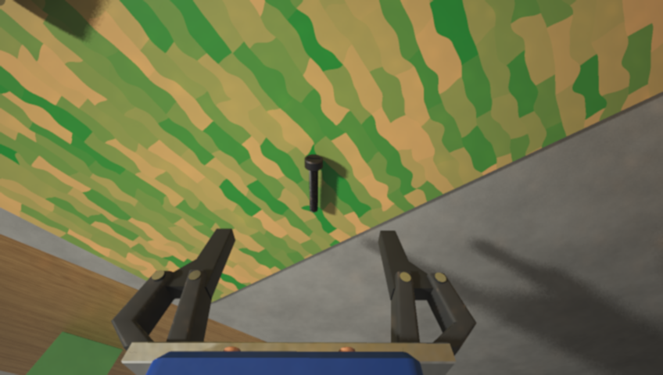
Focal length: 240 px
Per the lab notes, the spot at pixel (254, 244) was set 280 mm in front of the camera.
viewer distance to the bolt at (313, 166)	198 mm
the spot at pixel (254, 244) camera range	280 mm
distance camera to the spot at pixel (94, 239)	280 mm
